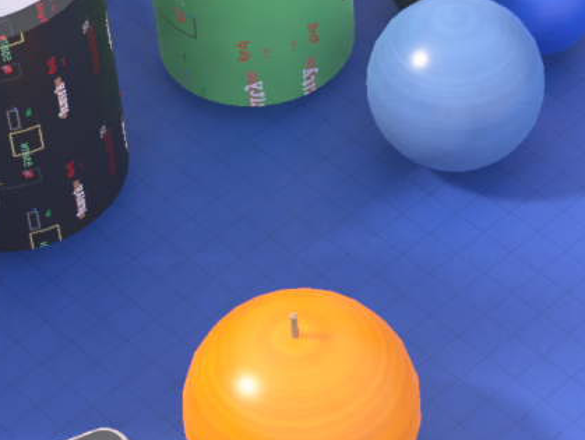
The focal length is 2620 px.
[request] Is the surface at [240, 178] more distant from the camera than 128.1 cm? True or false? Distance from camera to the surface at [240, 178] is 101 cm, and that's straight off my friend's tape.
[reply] False.
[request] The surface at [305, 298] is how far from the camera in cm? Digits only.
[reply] 87.3
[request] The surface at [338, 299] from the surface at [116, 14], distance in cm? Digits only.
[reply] 24.5
